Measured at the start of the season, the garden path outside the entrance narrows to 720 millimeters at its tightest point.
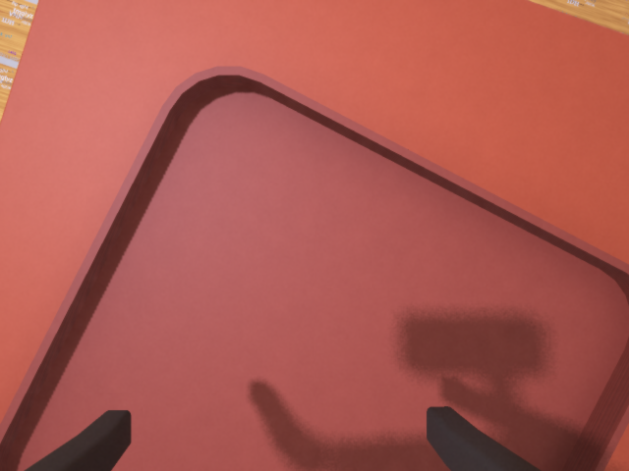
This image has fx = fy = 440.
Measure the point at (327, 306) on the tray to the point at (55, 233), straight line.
It's about 160 millimeters.
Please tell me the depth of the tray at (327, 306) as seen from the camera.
Close to 250 millimeters.
